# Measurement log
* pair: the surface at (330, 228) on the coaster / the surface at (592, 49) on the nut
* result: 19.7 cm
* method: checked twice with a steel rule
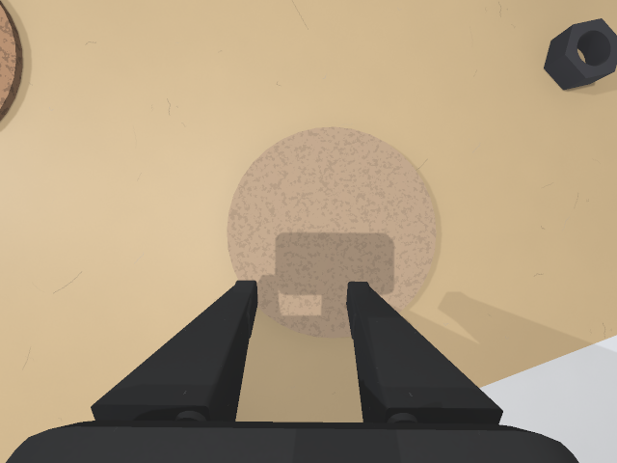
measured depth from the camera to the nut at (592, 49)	21.6 cm
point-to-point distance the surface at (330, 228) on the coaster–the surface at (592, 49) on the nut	19.7 cm
